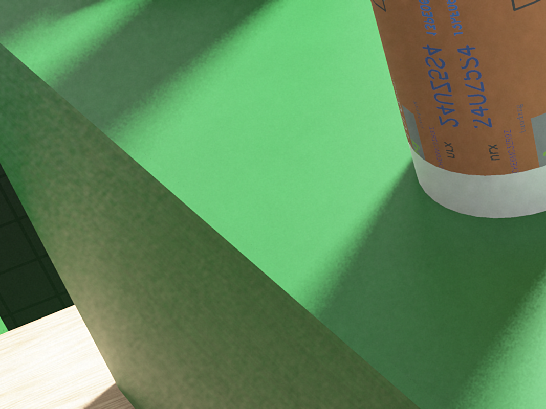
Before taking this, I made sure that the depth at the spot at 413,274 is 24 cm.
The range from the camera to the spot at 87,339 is 65 cm.
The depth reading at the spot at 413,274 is 24 cm.
